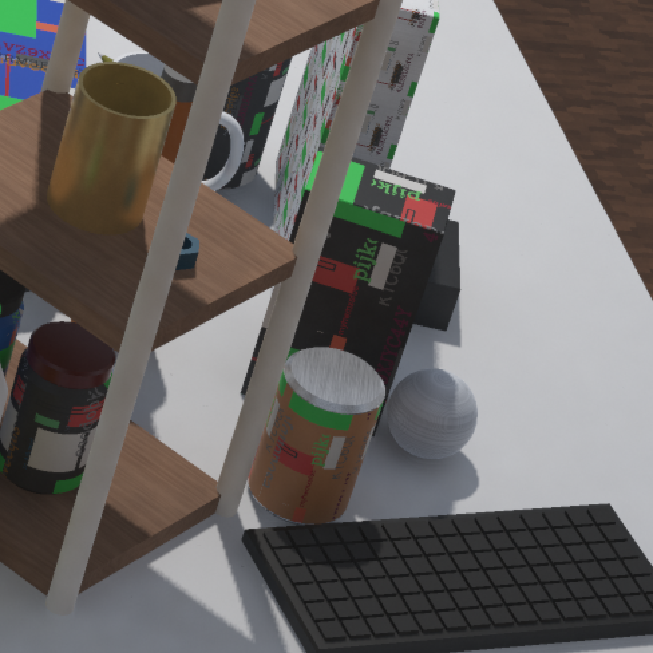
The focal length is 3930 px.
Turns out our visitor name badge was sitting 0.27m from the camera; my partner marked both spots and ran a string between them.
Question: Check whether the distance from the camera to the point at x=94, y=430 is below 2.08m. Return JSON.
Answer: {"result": false}

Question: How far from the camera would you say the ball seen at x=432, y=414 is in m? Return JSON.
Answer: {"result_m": 2.86}

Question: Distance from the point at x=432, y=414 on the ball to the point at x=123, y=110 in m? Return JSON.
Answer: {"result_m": 0.37}

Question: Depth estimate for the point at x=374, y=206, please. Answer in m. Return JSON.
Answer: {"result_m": 2.8}

